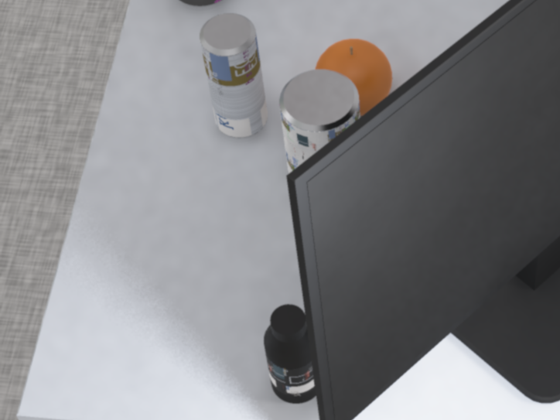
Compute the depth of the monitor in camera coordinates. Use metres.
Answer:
~1.2 meters
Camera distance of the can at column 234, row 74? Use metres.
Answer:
~1.46 meters
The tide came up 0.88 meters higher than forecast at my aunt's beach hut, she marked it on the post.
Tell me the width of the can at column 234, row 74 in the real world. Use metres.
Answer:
~0.05 meters
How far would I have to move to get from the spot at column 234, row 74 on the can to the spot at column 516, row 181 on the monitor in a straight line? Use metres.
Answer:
~0.37 meters
